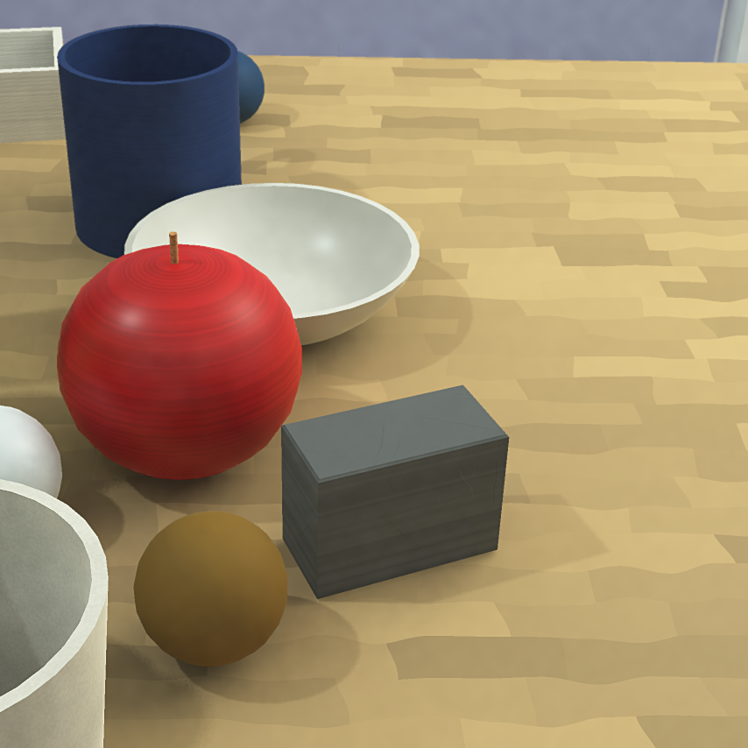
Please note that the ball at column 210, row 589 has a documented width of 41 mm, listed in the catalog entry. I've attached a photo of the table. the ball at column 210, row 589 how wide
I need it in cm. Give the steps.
Physical size: about 4.1 cm (your figure)
There's nothing to calculate: the width is 4.1 cm.
